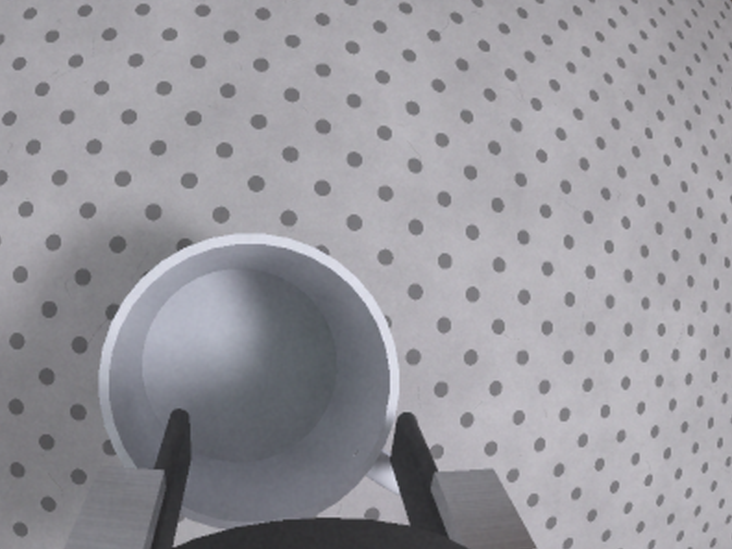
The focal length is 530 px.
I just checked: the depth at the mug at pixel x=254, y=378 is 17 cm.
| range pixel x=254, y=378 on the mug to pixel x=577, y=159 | 16 cm |
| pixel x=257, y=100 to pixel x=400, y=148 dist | 5 cm |
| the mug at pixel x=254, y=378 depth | 17 cm |
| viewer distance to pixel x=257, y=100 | 18 cm |
